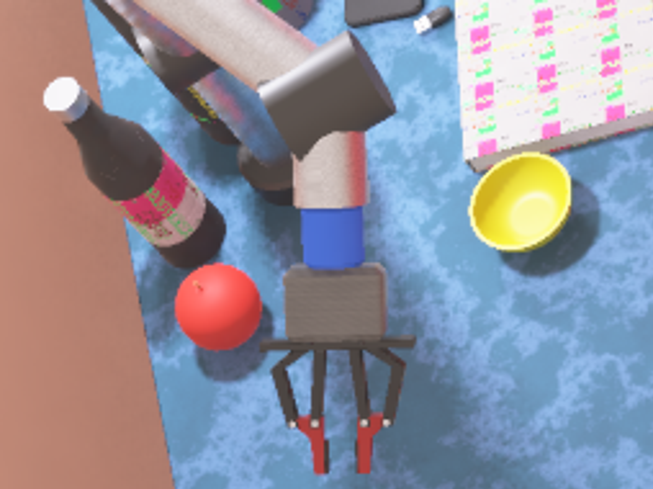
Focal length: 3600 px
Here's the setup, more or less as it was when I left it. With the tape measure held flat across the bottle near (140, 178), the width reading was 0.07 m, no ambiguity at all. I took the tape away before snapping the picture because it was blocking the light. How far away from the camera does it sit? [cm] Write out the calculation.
Real span ≈ 7.0 cm (from the question)
Endpoints: (106, 194), (159, 144)
Span in pixels = √((159 - 106)² + (194 - 144)²) = 73 px
Distance = focal length × real span / span in pixels = 3600 × 7.0 / 73 = 345.2 cm
